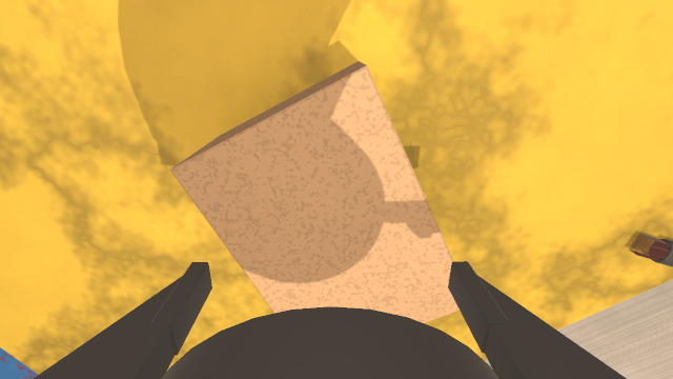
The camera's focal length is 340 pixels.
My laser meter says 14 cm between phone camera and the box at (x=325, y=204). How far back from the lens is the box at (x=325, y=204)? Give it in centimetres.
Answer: 14 cm
